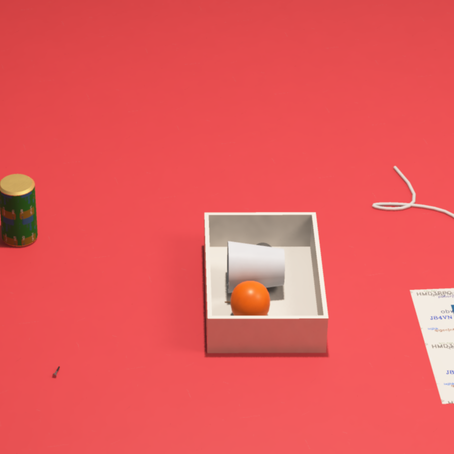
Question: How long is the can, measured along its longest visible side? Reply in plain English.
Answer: The span of the can along its longest direction is 0.13 metres.

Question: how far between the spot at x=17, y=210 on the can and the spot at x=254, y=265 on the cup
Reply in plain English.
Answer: The distance from the spot at x=17, y=210 on the can to the spot at x=254, y=265 on the cup is 0.45 metres.

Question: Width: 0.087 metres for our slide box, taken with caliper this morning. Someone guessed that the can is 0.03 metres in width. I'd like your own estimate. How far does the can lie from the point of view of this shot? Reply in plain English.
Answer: The can has a depth from the camera of 3.07 metres.

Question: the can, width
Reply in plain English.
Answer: The physical width of the can comes out to 0.06 metres.

